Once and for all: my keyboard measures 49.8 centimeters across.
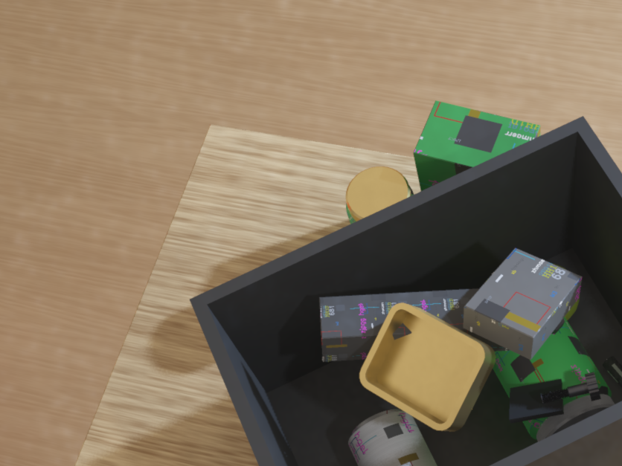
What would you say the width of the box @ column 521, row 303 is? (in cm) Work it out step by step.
Distance ≈ 91.0 cm
Edges: (489, 277), (555, 328)
Apparent size = √((555 − 489)² + (328 − 277)²) = 83 px
Focal length ≈ 1070 px
Physical size = distance × apparent size ÷ focal length = 91.0 × 83 ÷ 1070 = 7.1 cm
